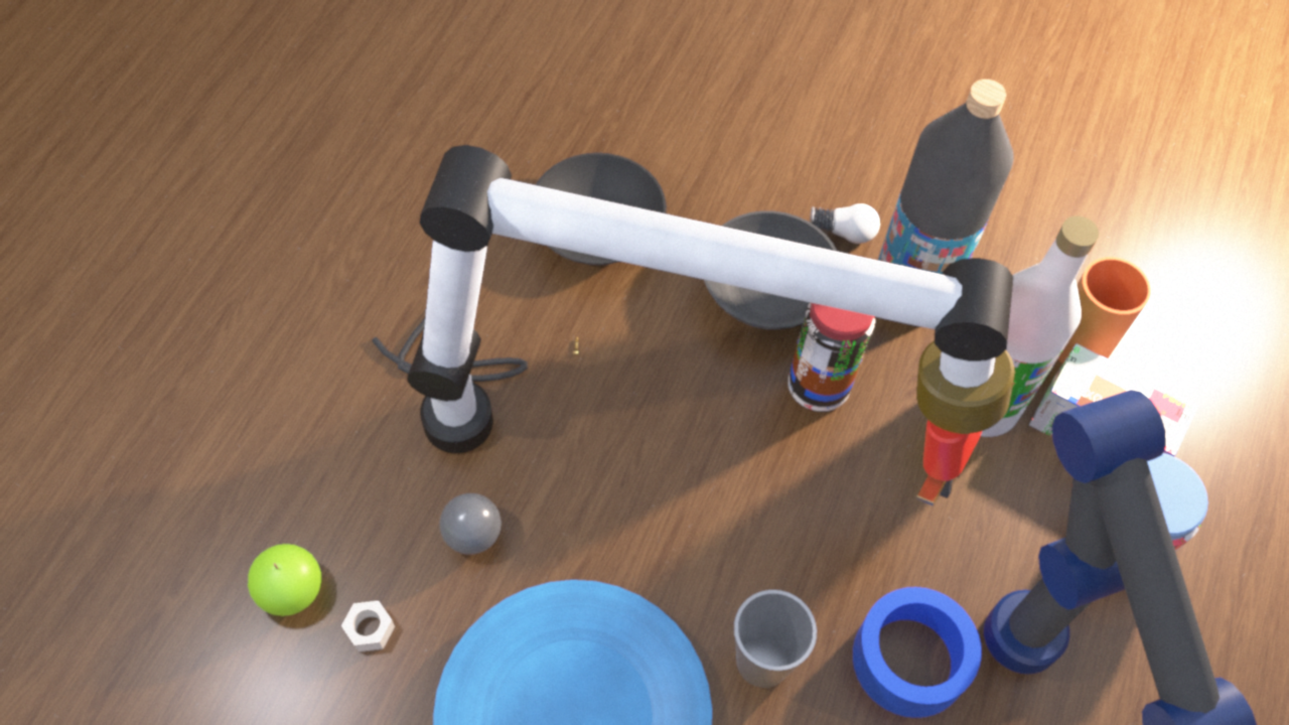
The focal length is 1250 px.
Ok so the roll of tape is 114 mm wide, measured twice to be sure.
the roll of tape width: 114 mm.
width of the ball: 61 mm.
